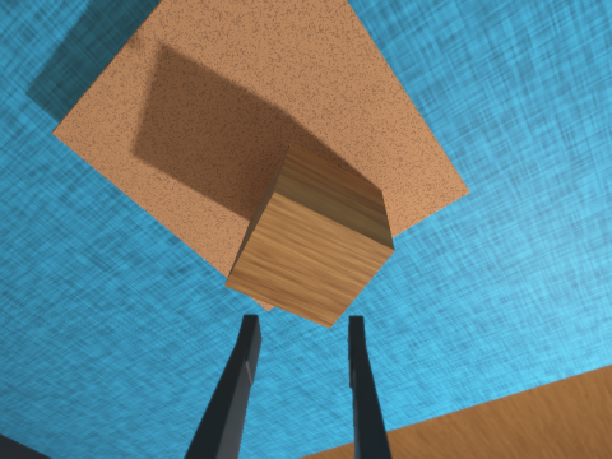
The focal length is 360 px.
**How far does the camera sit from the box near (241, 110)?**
19.5 cm

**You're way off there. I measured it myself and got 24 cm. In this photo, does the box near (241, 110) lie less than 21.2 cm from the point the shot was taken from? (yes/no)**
no

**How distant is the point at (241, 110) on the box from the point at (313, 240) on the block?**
10.5 cm

